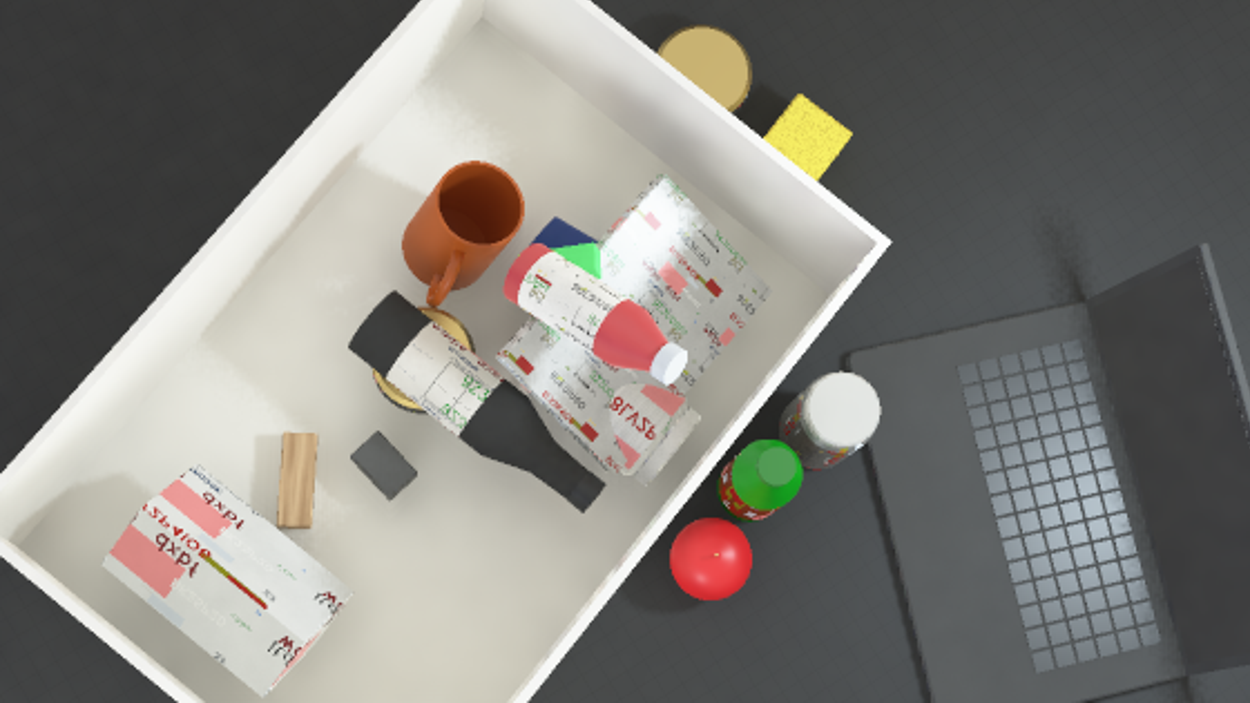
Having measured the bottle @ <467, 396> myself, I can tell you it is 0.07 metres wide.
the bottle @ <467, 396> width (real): 0.07 metres
